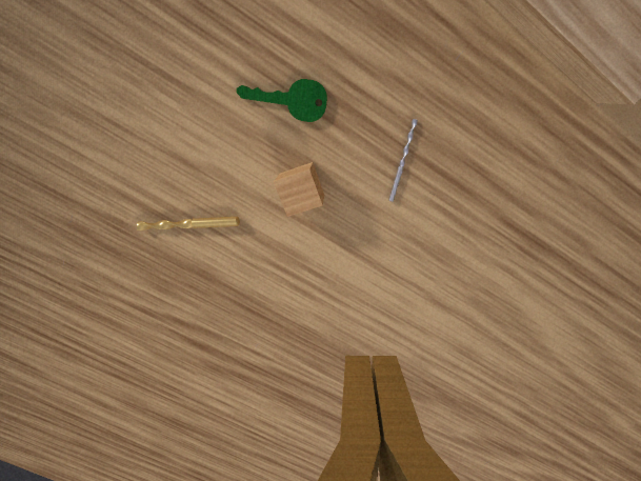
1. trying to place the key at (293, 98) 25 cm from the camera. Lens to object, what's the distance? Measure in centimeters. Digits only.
19.7
